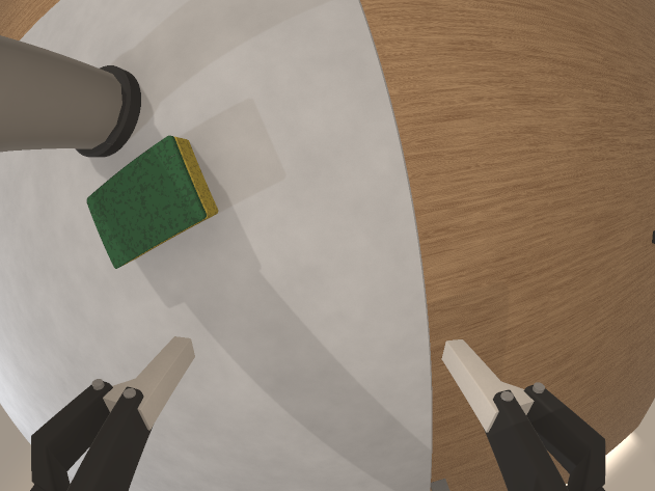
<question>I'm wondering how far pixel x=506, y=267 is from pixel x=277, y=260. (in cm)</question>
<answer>roughly 115 centimetres</answer>
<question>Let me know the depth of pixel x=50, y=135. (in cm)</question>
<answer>The depth is 12 centimetres.</answer>
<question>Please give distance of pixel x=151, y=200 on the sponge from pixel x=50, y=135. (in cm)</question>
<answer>10 centimetres or so.</answer>
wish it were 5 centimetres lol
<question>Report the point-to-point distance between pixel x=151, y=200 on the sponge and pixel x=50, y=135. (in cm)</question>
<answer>Just about 10 centimetres.</answer>
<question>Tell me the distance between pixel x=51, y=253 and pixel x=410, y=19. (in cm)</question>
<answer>~123 centimetres</answer>
